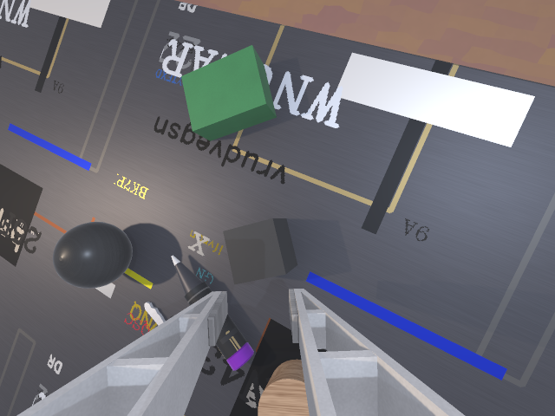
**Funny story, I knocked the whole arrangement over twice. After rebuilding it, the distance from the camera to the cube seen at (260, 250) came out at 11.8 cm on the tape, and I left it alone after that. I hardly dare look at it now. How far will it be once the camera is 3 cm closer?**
8.8 cm

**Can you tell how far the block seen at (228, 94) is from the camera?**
13.4 cm

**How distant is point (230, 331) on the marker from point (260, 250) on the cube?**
5 cm

